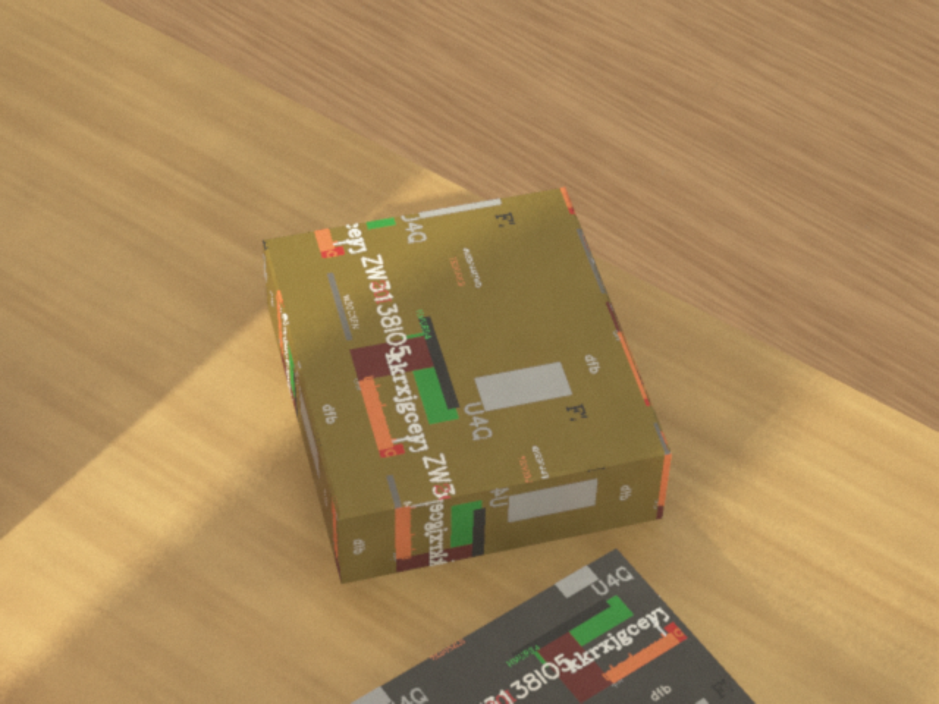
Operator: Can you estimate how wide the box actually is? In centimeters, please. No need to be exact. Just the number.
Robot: 8
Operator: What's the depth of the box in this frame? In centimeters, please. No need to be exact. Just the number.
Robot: 52
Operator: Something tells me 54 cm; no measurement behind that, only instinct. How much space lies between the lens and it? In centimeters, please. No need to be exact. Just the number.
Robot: 52
